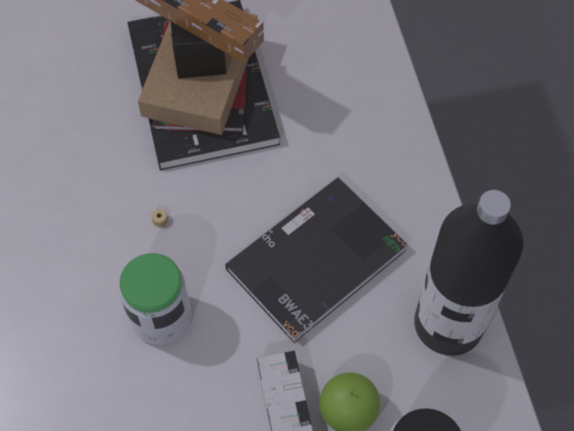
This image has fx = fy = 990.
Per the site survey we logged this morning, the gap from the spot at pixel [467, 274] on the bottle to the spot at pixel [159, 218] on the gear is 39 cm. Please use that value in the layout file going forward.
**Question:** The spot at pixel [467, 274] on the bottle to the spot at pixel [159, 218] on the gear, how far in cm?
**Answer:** 39 cm

